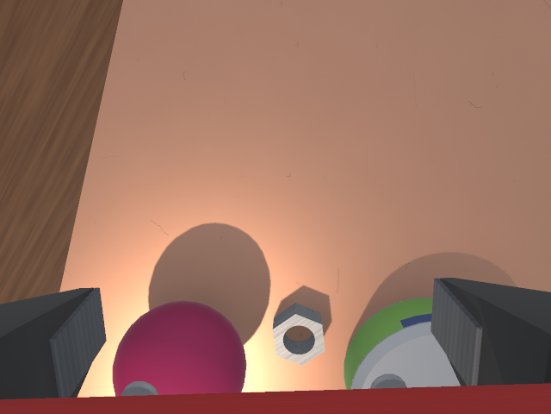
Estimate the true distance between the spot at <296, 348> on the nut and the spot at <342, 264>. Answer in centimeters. 5.1
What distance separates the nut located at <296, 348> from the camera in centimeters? 24.5
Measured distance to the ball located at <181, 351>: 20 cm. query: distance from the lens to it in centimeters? 20
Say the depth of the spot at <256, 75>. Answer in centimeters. 22.5
